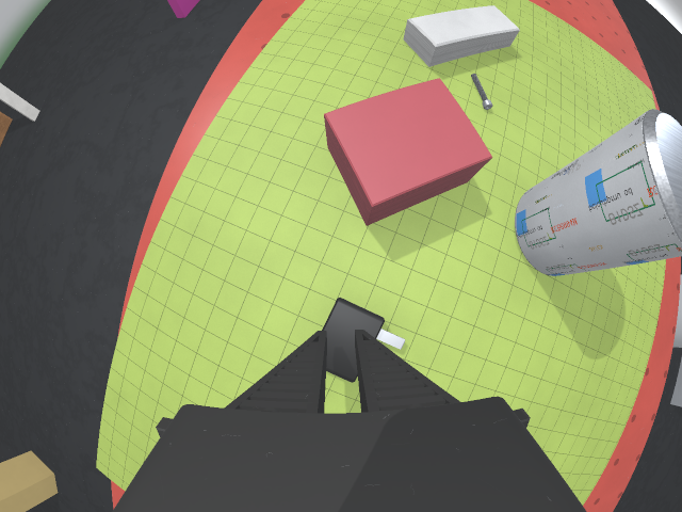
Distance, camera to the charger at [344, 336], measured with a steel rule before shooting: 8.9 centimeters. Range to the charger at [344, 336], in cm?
8.9 centimeters
